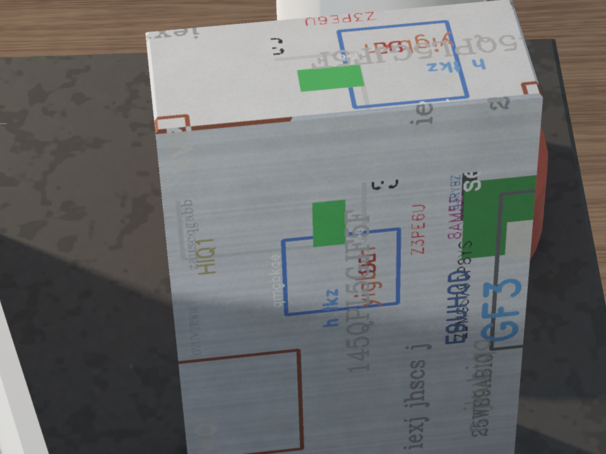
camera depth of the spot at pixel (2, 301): 0.67 meters
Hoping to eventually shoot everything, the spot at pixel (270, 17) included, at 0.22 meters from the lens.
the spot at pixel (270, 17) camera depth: 1.99 meters
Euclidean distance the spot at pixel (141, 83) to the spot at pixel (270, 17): 1.25 meters
